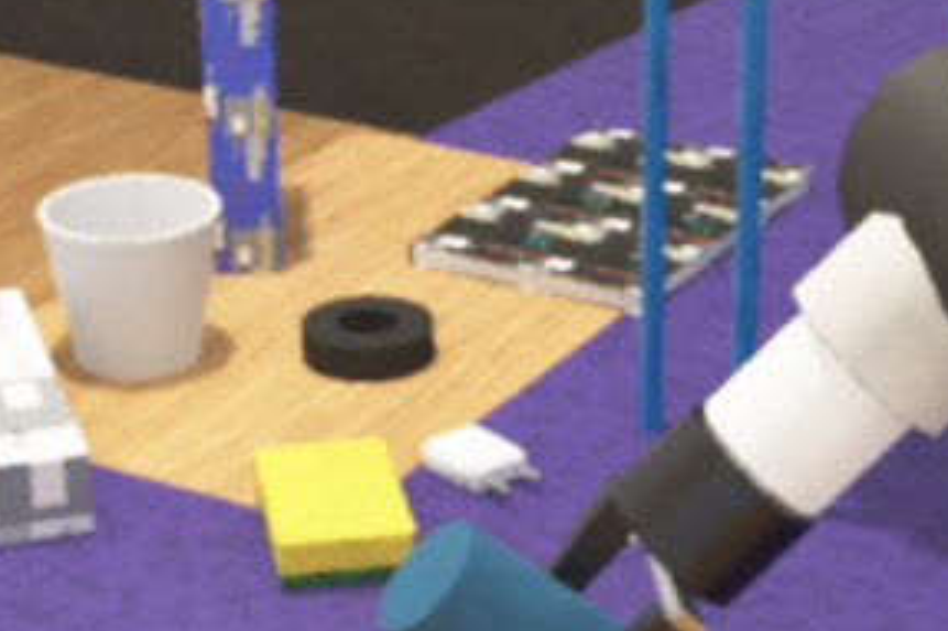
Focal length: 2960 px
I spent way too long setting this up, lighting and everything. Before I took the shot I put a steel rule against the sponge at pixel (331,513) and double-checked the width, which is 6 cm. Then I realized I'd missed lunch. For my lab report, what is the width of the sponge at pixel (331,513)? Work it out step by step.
Real size: about 6.0 cm (as stated)
No estimate is needed, so the answer is 6.0 cm.
